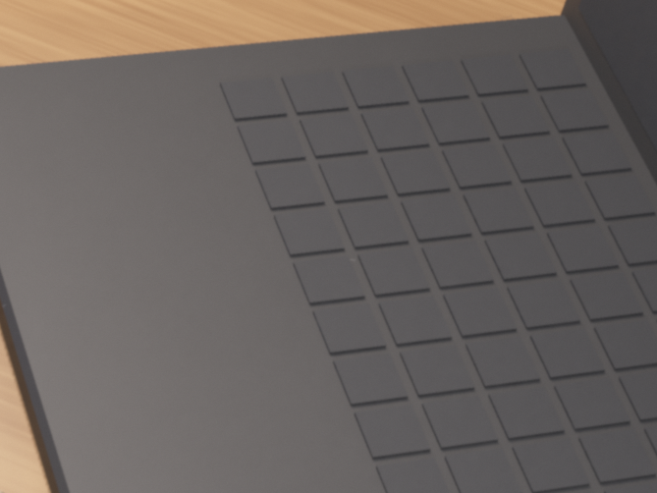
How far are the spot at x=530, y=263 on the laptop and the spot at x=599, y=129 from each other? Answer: 6.6 cm
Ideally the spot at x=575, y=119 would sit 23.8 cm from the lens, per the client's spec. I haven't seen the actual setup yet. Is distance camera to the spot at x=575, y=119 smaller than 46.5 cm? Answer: no
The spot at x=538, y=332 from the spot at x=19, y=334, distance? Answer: 14.2 cm
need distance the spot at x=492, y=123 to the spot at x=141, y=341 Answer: 14.2 cm
